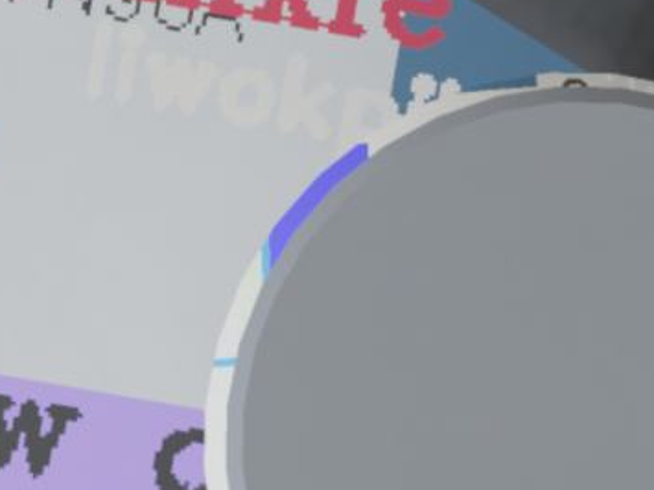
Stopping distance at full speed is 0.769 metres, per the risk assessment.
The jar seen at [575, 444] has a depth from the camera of 0.365 metres.
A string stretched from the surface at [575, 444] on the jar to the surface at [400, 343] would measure 0.023 metres.
